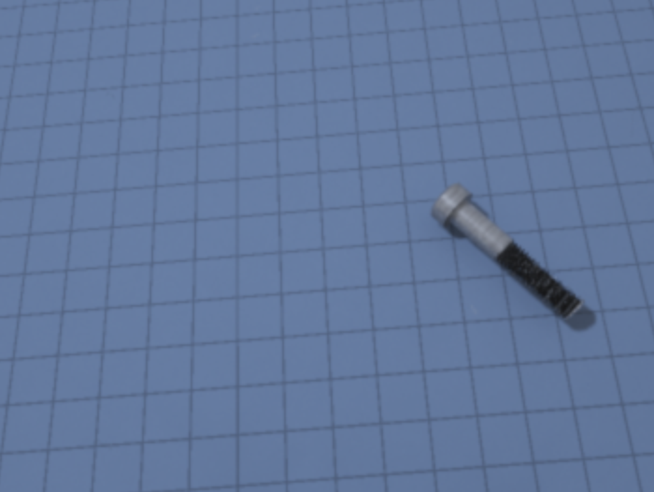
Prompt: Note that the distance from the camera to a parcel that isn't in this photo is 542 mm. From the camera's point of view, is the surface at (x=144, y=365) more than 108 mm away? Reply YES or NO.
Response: YES

